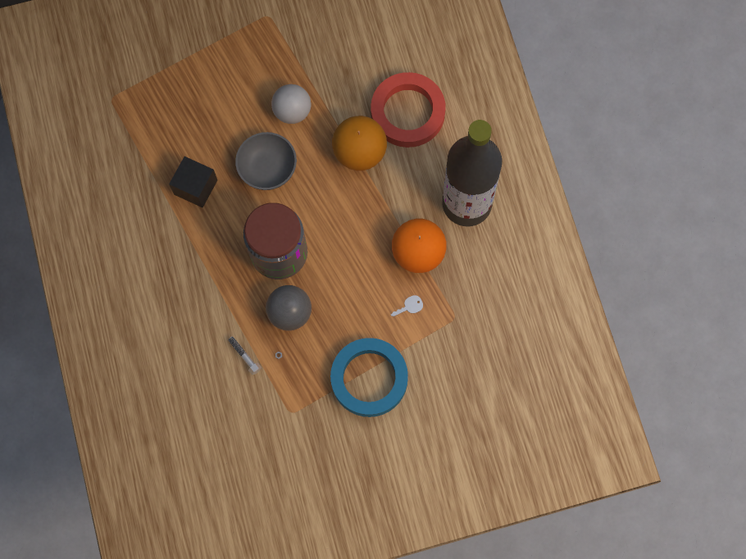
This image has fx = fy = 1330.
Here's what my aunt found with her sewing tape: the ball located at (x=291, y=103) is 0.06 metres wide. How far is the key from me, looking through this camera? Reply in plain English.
2.04 metres from the camera.
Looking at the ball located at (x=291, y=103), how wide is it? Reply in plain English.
0.06 metres wide.
